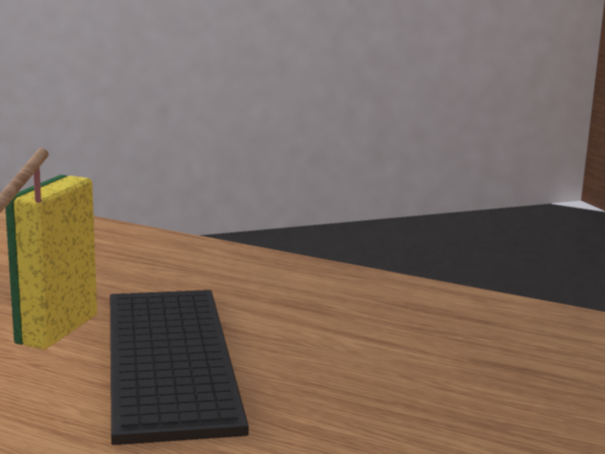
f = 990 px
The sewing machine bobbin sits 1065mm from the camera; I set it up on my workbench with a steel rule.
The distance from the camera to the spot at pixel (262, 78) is 4252mm.
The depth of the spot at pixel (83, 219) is 642mm.
